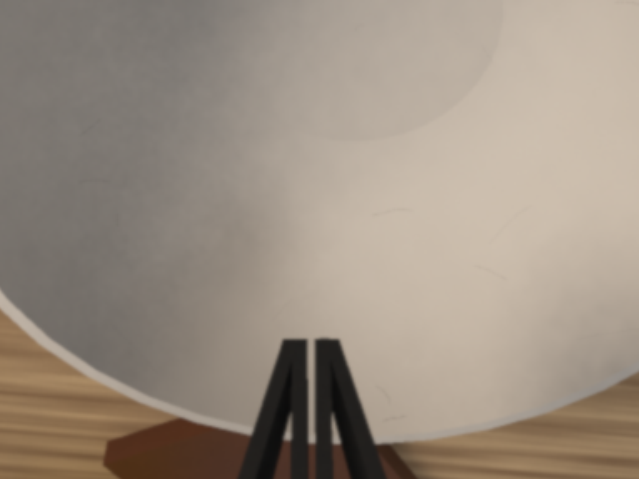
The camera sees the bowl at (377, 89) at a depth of 8.1 inches.
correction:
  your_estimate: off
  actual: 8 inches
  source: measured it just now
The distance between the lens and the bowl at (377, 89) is 8 inches.
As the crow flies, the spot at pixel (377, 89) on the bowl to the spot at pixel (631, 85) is 2.1 inches.
